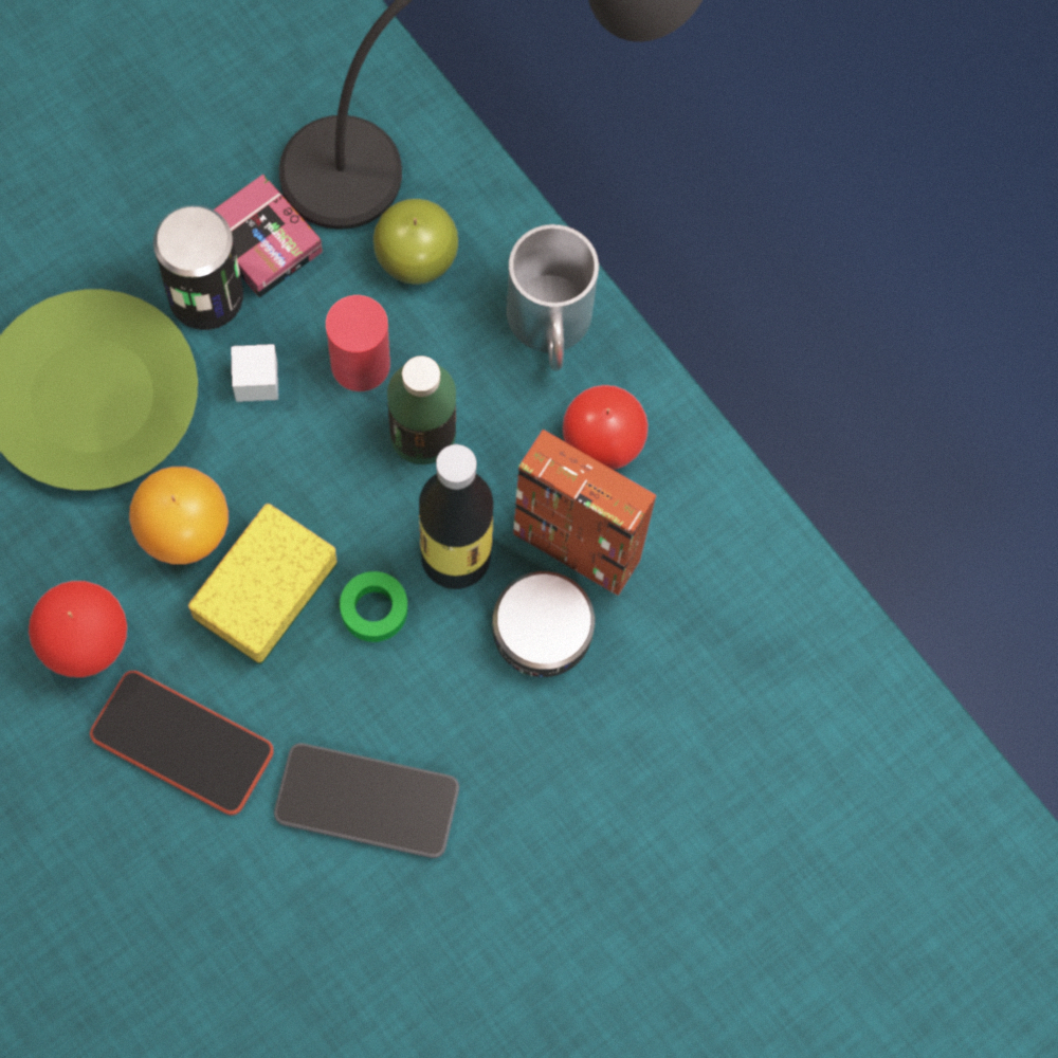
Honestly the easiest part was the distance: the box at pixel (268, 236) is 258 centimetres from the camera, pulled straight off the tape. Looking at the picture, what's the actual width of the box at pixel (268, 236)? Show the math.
Depth = 258.0 cm (your figure)
Opposite edges: (236, 254), (294, 211)
Size in pixels = √((294 − 236)² + (254 − 211)²) = 72 px
Focal length ≈ 2390 px
True size = depth × size in pixels / focal length = 258.0 × 72 / 2390 = 7.8 cm
